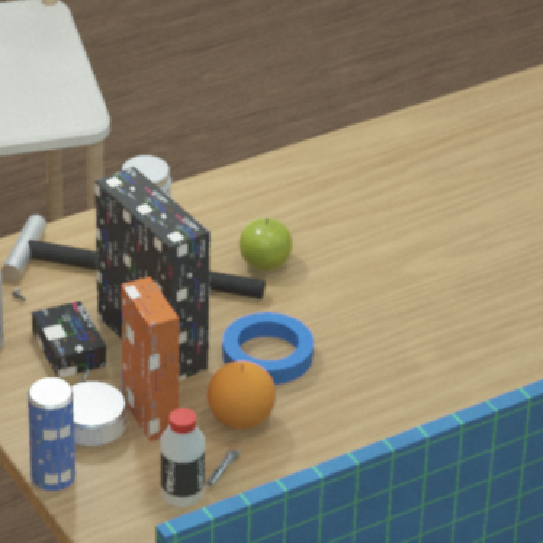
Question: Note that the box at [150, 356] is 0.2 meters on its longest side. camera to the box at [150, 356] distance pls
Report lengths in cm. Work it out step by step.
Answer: Actual size ≈ 20.0 cm (from the question)
Edge pixels: (150, 278), (150, 440)
Size in the image = 440 − 278 = 162 px
Focal length ≈ 2670 px
Distance = focal length × actual size / size in the image = 2670 × 20.0 / 162 = 329.6 cm
